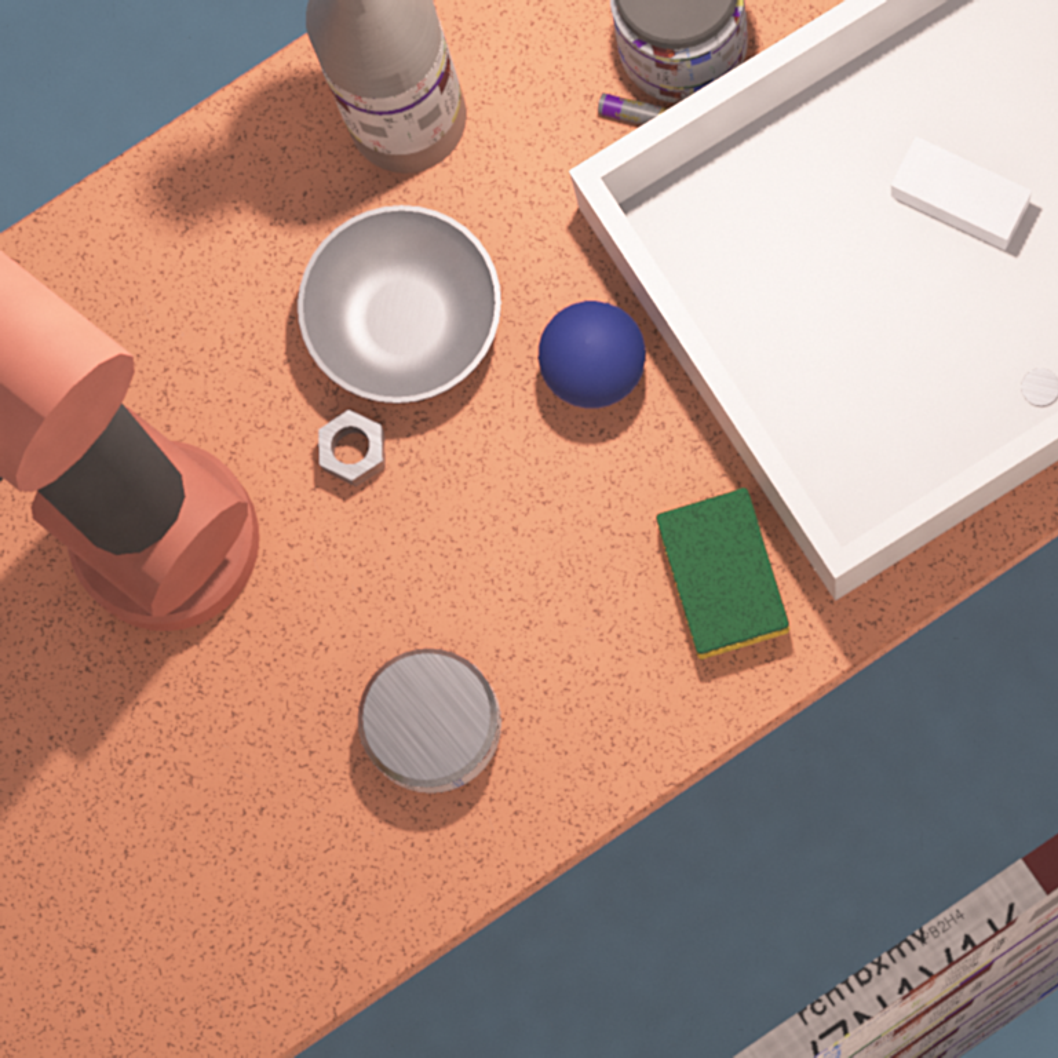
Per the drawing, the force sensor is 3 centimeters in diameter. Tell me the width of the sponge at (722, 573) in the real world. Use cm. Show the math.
Depth ≈ 219.8 cm
Edges: (676, 587), (770, 558)
Size in the image = √((770 − 676)² + (587 − 558)²) = 98 px
Focal length ≈ 3610 px
Actual size = depth × size in the image ÷ focal length = 219.8 × 98 ÷ 3610 = 6.0 cm
